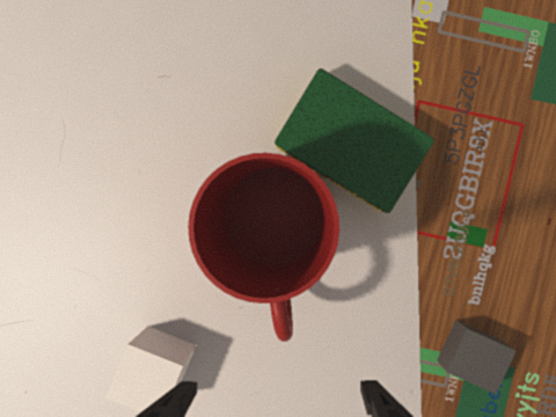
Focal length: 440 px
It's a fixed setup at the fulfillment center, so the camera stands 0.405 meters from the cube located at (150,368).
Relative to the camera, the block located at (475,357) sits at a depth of 0.416 meters.
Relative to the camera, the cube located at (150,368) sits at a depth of 0.405 meters.
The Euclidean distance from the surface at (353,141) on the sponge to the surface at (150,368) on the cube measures 0.279 meters.
